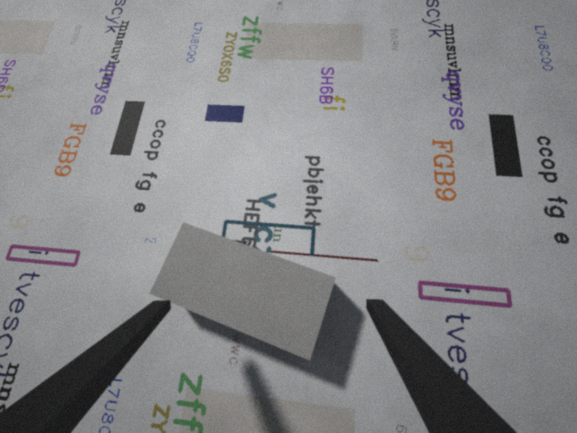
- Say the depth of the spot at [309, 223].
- 152 mm
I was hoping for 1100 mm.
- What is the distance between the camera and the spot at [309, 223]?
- 152 mm
